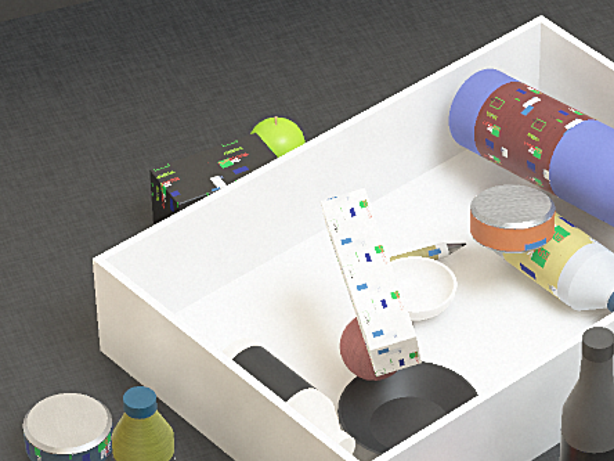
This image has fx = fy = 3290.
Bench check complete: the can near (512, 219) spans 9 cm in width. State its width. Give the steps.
Real size ~ 9.0 cm (given)
So the width is 9.0 cm.
